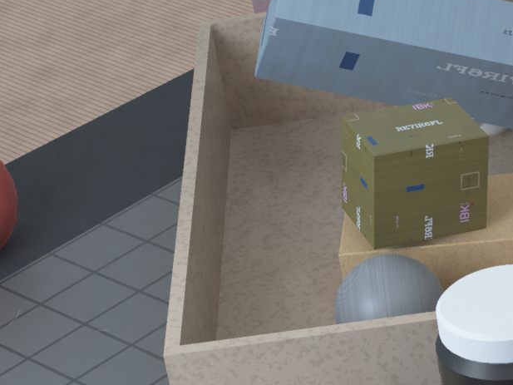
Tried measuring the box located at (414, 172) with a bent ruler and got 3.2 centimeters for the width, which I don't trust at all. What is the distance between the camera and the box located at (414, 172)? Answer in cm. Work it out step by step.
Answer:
Real span ≈ 8.0 cm
Opposite edges: (341, 185), (487, 160)
Span in the image = √((487 − 341)² + (185 − 160)²) = 148 px
Focal length ≈ 2310 px
Depth = focal length × real span ÷ span in the image = 2310 × 8.0 ÷ 148 = 124.9 cm
